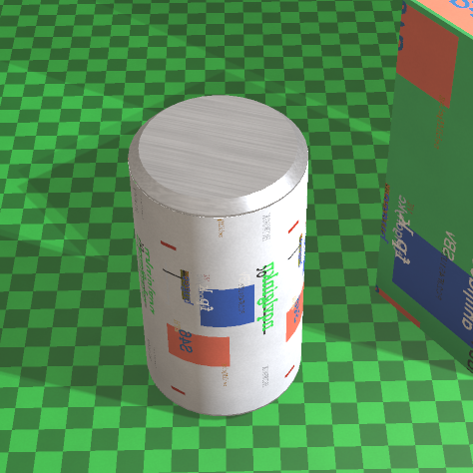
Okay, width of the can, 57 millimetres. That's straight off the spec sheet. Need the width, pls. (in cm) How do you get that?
Real span ~ 5.7 cm (given)
There's nothing to calculate: the width is 5.7 cm.
